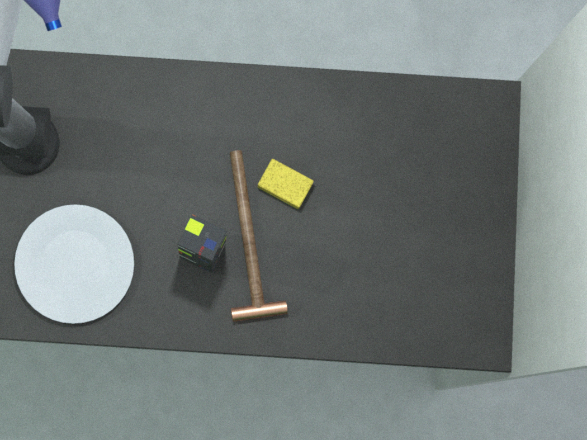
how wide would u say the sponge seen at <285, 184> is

Approximately 0.2ft.

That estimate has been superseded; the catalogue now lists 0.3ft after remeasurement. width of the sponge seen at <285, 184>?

It's 0.3ft, as stated.

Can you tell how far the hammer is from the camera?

12.8ft.

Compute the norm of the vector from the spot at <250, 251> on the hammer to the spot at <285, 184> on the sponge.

0.7ft

